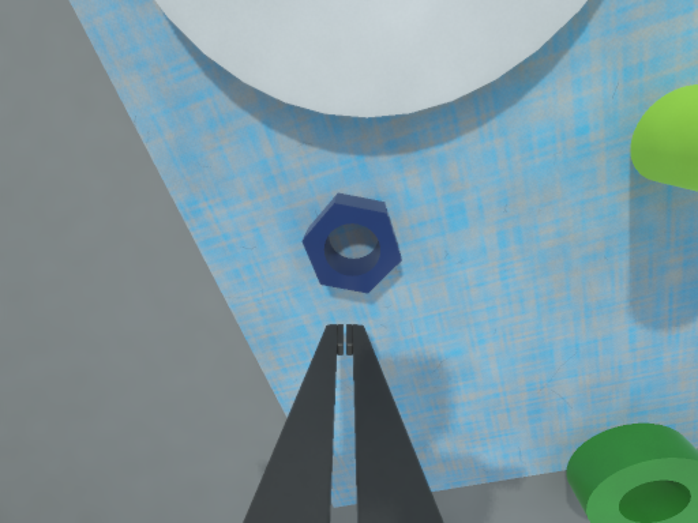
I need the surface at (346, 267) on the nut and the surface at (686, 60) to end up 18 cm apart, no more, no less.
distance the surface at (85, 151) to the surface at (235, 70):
7.5 cm
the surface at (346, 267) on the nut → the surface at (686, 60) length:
13.1 cm
